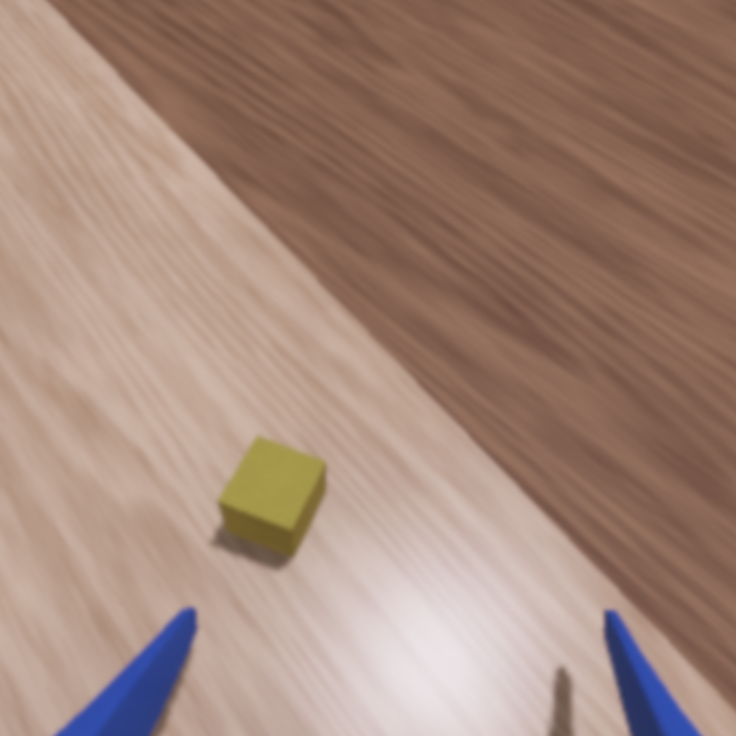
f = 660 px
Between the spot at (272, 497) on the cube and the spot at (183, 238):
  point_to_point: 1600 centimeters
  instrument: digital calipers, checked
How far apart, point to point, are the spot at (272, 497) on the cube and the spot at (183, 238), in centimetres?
About 10.1 centimeters, going by the photo. Is 1600 centimeters a typo?
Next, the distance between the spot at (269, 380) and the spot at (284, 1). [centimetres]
21.2 centimeters
